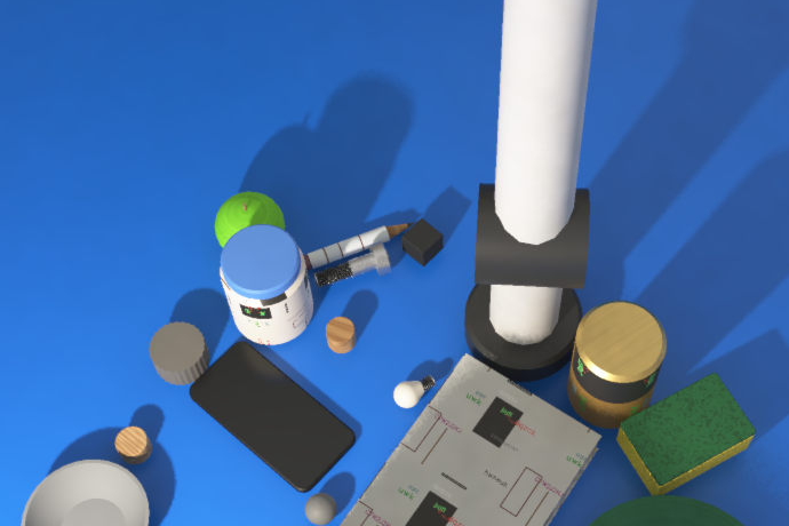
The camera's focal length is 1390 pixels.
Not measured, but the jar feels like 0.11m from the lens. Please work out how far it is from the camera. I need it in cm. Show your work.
Physical size: about 7.0 cm
Endpoints: (226, 297), (306, 271)
Apparent size = sqrt((306 - 226)^2 + (297 - 271)^2) = 84 px
Distance = focal length * physical size / apparent size = 1390 * 7.0 / 84 = 115.8 cm
